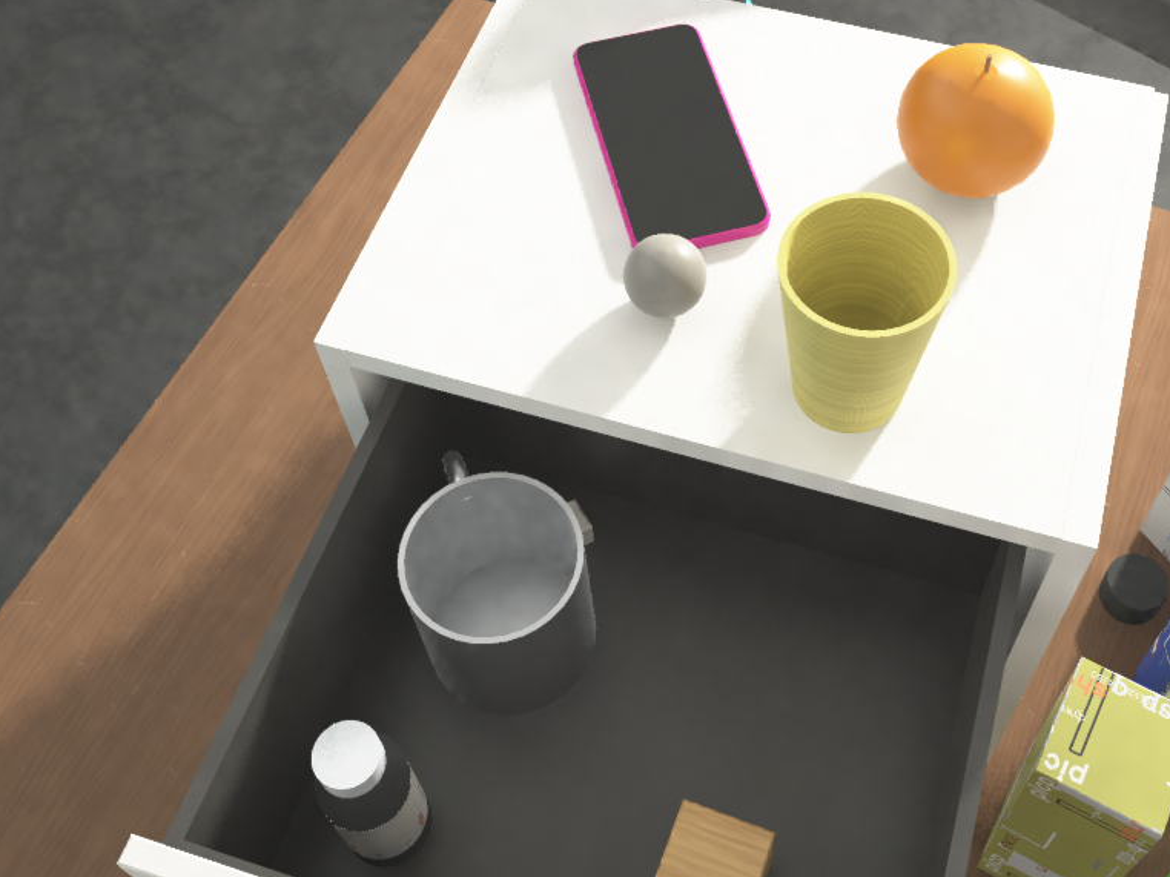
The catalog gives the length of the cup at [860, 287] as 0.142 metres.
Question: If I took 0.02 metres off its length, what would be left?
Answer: 0.122 metres

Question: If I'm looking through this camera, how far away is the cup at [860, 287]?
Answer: 0.888 metres

